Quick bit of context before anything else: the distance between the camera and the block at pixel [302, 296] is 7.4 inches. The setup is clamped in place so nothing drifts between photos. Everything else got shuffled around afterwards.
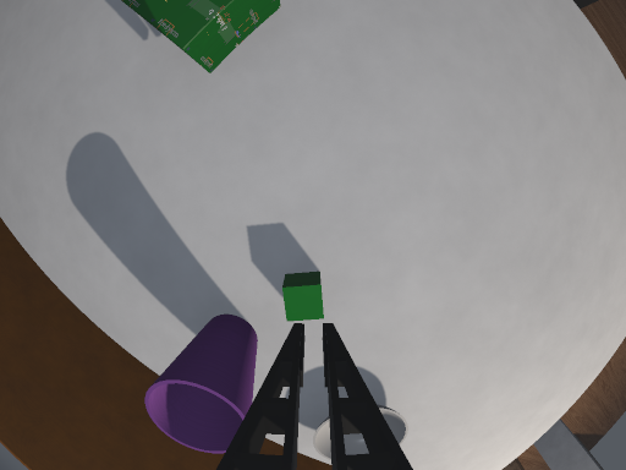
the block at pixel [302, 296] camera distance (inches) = 7.4
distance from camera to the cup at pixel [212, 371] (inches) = 5.6
